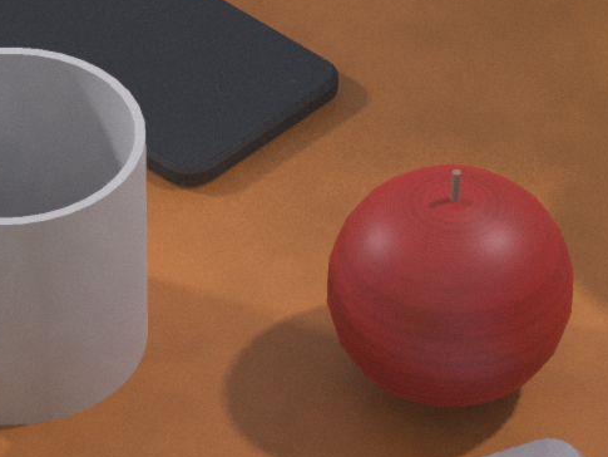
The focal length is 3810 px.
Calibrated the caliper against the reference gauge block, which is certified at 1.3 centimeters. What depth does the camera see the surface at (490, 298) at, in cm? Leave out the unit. 109.1
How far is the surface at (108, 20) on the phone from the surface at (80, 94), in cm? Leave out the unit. 12.8
